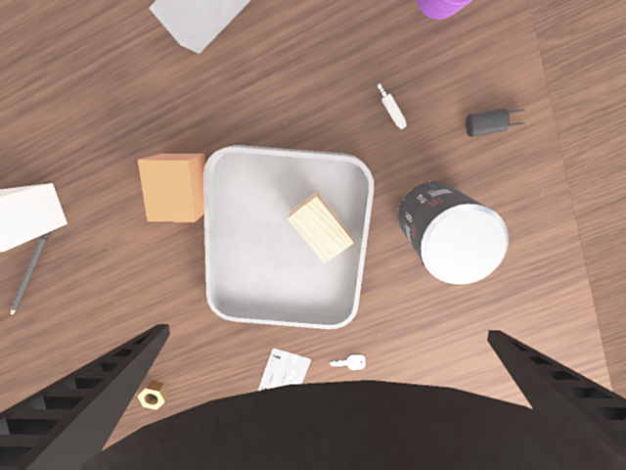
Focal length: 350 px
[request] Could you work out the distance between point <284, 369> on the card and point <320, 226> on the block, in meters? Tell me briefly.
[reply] About 0.22 m apart.
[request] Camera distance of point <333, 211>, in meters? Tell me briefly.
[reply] Somewhere near 0.4 m.
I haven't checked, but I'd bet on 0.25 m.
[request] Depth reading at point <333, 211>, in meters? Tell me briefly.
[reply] Roughly 0.4 m.
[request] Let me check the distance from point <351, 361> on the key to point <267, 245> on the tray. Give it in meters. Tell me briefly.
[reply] Approximately 0.2 m.
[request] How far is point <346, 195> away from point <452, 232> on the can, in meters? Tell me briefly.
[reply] 0.14 m or so.
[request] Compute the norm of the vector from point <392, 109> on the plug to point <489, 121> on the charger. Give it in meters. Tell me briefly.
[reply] About 0.1 m.
